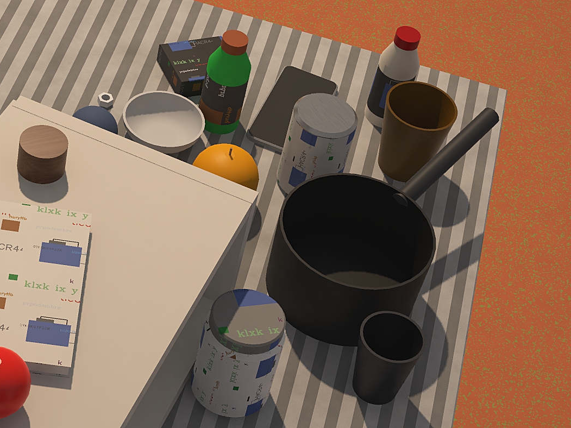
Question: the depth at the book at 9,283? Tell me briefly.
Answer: I'd estimate 4.7 ft.

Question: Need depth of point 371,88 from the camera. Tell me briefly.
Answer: Depth: 6.4 ft.

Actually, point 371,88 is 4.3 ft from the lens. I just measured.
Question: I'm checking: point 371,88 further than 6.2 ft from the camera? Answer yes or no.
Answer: no

